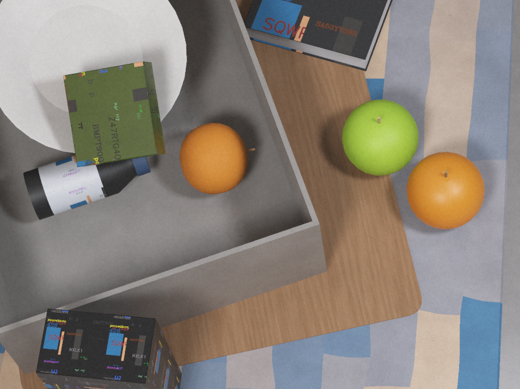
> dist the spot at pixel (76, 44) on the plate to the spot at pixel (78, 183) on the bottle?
I get 0.13m.
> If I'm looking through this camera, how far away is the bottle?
It's 1.57m away.
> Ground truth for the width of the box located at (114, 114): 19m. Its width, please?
Roughly 0.08m. The 19m figure must have the wrong number or unit.
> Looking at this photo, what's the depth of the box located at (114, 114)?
About 1.5m from the camera.
